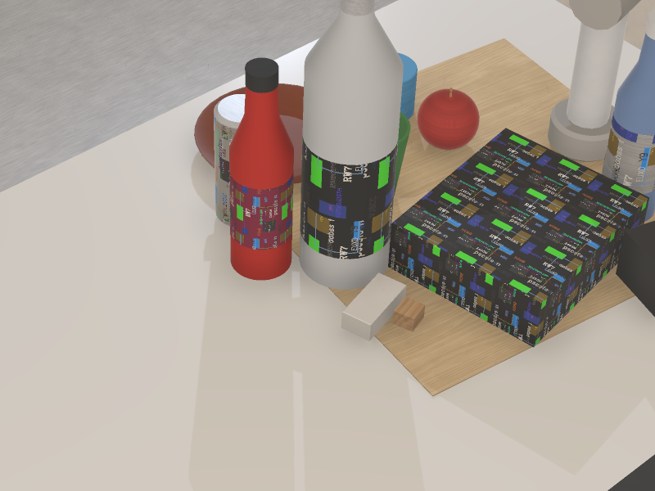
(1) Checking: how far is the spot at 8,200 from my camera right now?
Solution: The depth is 5.3 ft.
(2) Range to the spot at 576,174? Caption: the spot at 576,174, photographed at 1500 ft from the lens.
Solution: About 5.2 ft, going by the photo. Is 1500 ft a typo?
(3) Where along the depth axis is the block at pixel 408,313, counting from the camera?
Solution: Close to 4.9 ft.
